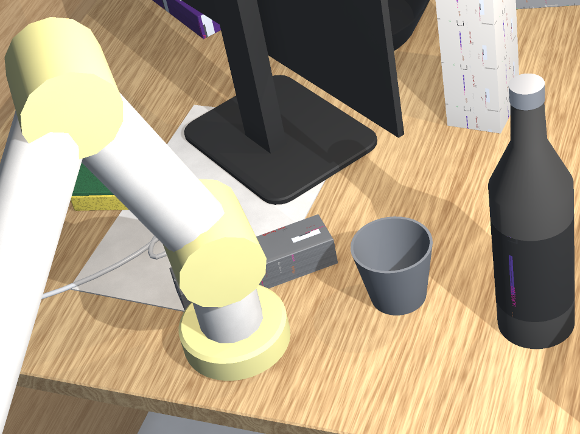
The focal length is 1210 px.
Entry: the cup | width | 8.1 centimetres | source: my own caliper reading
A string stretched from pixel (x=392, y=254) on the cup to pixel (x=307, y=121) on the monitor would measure 29.5 centimetres.
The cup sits 131.5 centimetres from the camera.
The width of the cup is 8.1 centimetres.
